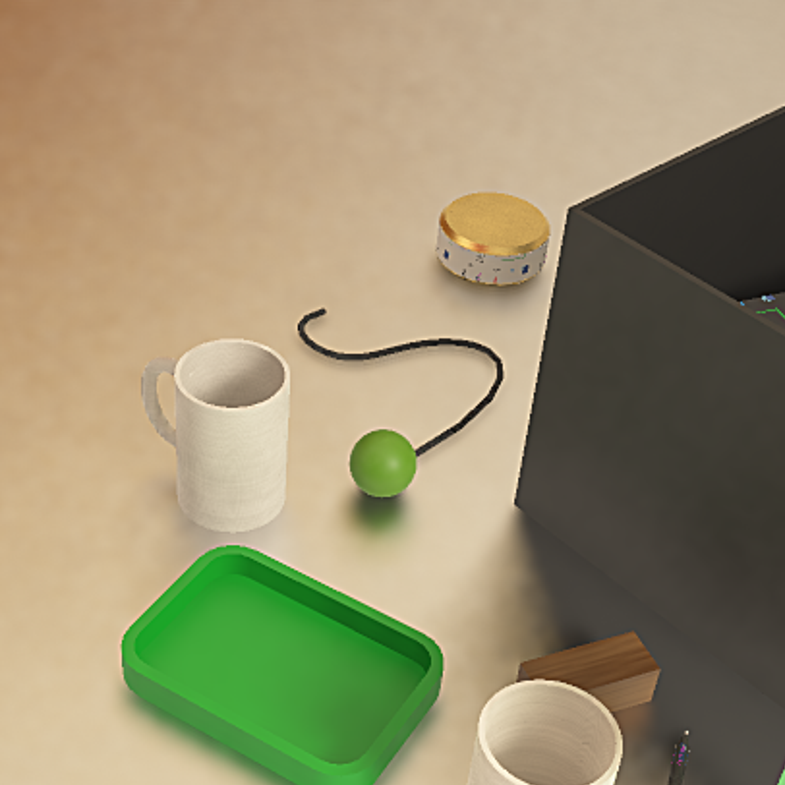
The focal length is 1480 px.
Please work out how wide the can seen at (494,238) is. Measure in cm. 8.1 cm
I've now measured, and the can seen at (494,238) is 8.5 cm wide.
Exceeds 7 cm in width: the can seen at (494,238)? Yep
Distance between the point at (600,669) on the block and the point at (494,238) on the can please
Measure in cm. 43.2 cm
